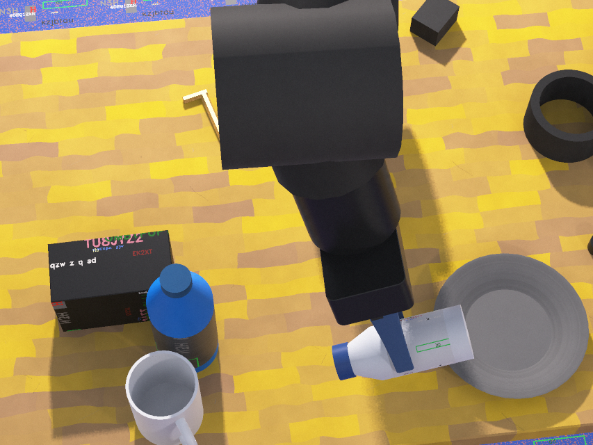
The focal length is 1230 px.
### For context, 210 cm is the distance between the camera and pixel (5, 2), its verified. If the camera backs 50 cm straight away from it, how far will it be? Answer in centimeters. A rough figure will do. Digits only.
260

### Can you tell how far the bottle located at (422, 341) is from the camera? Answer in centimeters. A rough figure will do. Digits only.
89

